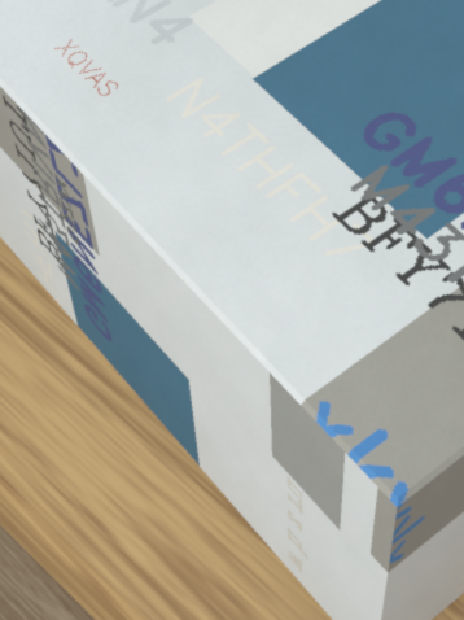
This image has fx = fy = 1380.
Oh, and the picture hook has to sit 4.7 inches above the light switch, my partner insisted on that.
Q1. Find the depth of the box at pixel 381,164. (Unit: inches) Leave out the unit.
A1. 9.2

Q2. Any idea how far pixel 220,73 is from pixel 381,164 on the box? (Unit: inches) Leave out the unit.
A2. 1.4

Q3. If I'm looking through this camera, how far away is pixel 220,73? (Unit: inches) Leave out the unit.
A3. 9.6

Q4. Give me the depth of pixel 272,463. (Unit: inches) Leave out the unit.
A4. 9.4

